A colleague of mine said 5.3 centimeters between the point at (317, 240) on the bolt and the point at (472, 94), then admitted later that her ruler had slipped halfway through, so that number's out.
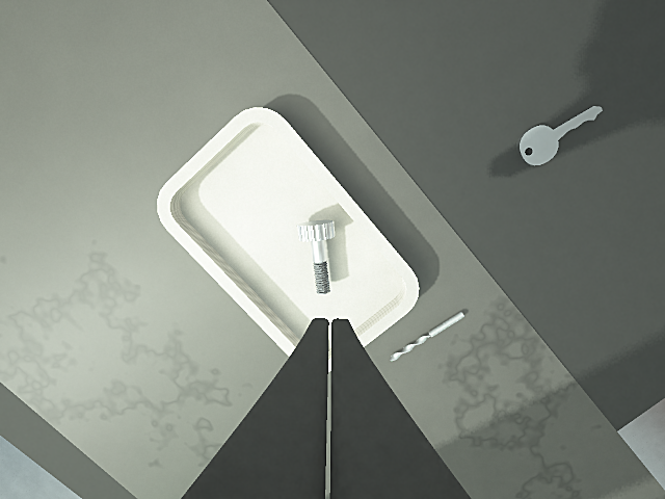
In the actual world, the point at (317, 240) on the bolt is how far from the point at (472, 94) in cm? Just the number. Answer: 11
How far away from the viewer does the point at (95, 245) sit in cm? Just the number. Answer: 20.2
